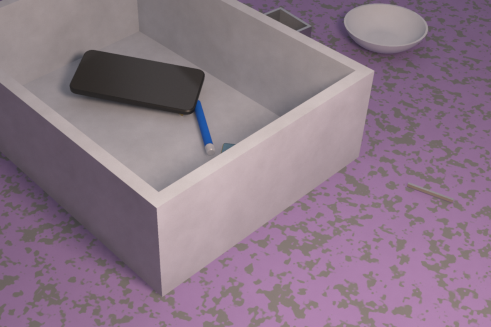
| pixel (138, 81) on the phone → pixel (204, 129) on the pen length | 114 millimetres. |
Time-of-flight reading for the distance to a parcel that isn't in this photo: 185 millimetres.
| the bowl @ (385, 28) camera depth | 1056 millimetres. |
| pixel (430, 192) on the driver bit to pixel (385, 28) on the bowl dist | 342 millimetres. |
